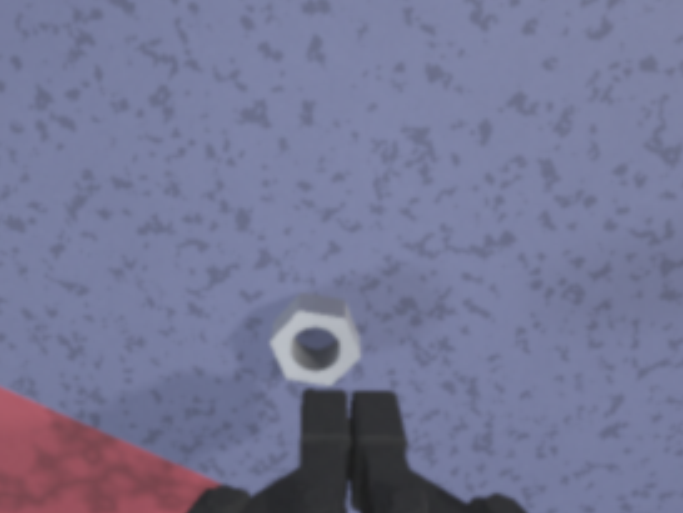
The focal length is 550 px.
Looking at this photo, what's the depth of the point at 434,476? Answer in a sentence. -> The point at 434,476 is at a depth of 0.163 metres.
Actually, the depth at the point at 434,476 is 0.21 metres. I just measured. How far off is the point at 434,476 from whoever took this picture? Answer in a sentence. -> The depth of the point at 434,476 is 0.21 metres.
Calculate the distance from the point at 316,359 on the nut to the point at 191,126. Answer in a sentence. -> The vector from the point at 316,359 on the nut to the point at 191,126 has a length of 0.083 metres.
